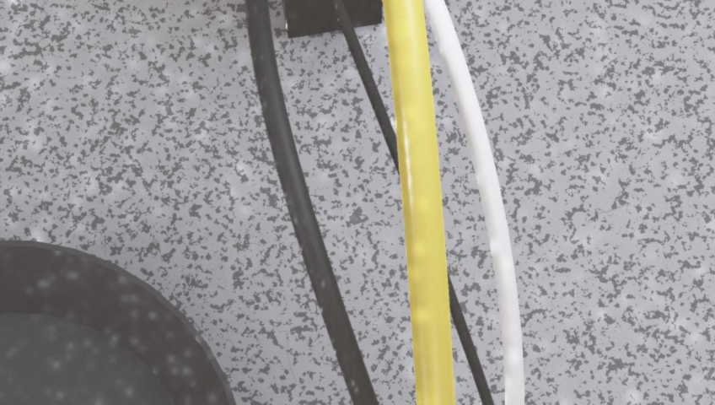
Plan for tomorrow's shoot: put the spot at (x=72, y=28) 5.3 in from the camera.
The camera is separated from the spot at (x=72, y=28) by 38.6 in.
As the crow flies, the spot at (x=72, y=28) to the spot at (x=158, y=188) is 4 in.
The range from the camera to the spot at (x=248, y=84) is 38.2 in.
